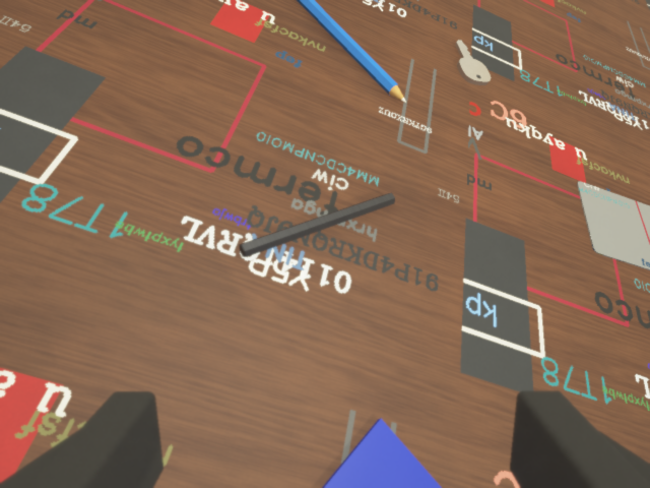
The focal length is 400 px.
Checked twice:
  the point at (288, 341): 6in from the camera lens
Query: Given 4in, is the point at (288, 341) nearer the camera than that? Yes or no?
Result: No
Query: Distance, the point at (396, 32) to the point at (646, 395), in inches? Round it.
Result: 10
